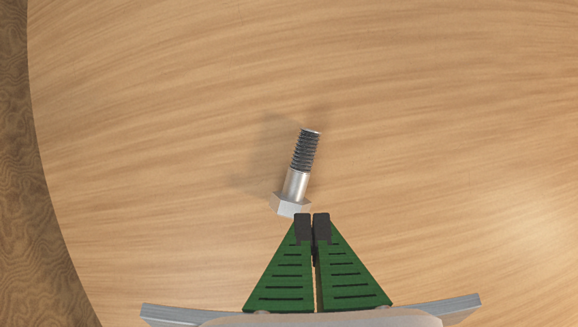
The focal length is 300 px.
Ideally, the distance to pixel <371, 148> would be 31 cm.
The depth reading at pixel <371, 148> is 21 cm.
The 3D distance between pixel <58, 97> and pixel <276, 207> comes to 22 cm.
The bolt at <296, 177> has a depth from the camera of 20 cm.
